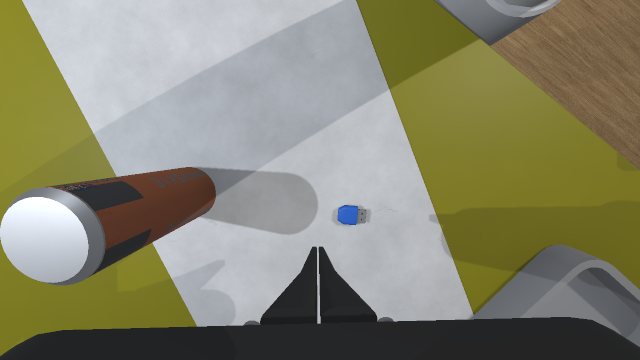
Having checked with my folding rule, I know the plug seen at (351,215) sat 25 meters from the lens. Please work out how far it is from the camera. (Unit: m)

25 meters can't be right. It looks like about 0.241 meters.

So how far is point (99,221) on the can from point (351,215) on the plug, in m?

0.189 meters

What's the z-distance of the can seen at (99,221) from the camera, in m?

0.121 meters

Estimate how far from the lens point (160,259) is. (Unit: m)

0.264 meters

